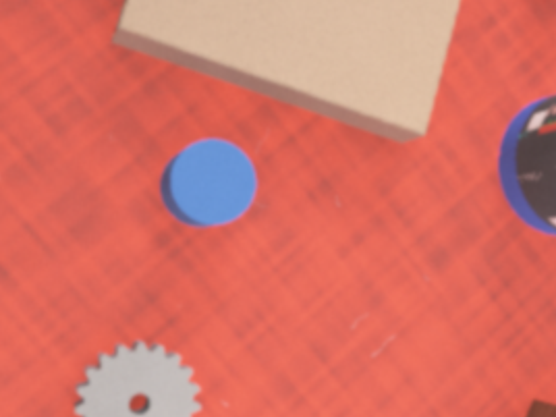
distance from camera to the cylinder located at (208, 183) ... 35 cm.
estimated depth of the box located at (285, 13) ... 36 cm.
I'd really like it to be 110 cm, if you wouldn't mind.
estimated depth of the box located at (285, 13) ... 36 cm.
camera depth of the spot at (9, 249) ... 35 cm.
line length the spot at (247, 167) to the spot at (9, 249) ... 9 cm.
